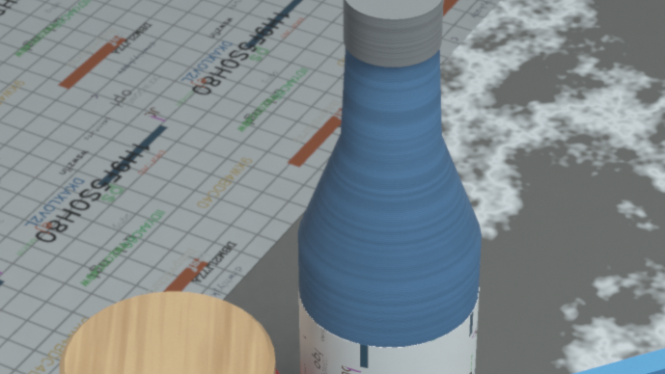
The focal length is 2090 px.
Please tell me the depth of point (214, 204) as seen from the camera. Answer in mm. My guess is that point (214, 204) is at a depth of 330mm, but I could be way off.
2253

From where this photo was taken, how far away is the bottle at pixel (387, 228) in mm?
652

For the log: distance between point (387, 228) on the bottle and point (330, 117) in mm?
1731

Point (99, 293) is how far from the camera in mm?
2138

